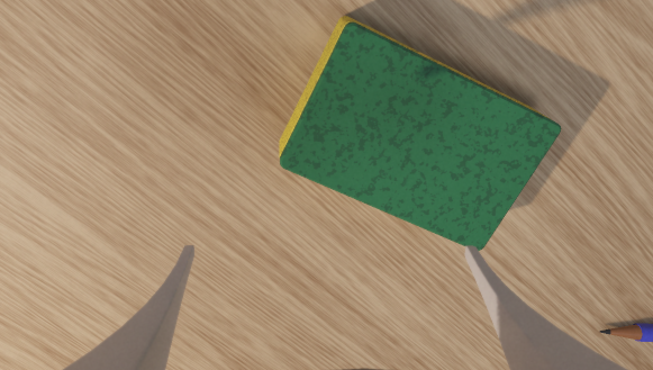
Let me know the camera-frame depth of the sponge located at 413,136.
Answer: Approximately 25.7 cm
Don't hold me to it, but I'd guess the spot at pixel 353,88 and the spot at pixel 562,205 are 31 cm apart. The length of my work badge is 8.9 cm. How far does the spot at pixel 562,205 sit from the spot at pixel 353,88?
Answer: Approximately 14.5 cm
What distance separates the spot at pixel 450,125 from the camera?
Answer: Approximately 25.7 cm
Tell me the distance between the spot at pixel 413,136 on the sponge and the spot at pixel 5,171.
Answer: Approximately 20.5 cm
